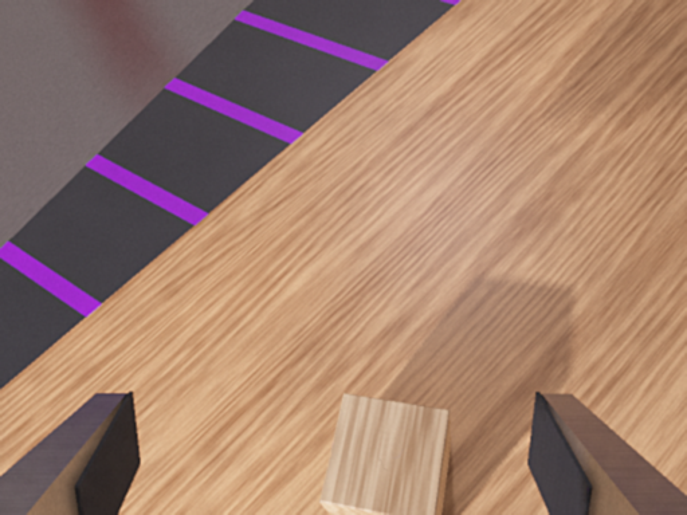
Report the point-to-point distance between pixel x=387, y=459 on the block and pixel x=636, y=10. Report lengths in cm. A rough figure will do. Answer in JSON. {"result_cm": 22}
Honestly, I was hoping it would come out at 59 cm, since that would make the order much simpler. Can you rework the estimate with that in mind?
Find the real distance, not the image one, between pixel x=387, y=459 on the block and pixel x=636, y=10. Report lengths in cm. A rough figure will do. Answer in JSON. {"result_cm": 22}
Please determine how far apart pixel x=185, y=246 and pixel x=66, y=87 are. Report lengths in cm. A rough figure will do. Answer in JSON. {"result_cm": 134}
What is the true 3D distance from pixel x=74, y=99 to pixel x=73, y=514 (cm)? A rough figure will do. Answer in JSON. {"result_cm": 145}
